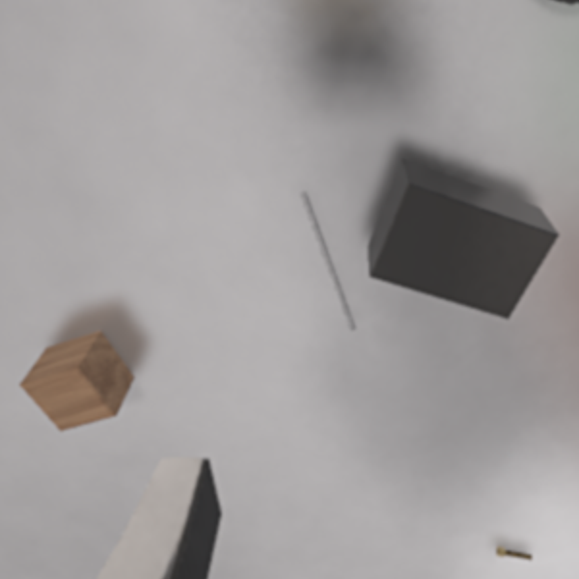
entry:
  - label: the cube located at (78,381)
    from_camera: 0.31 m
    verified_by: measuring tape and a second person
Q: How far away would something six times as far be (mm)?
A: That would be 1860mm.
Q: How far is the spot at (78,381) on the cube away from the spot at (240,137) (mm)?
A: The distance from the spot at (78,381) on the cube to the spot at (240,137) is 151mm.
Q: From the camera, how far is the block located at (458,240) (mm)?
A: The range from the camera to the block located at (458,240) is 254mm.
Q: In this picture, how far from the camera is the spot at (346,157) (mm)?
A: The range from the camera to the spot at (346,157) is 274mm.
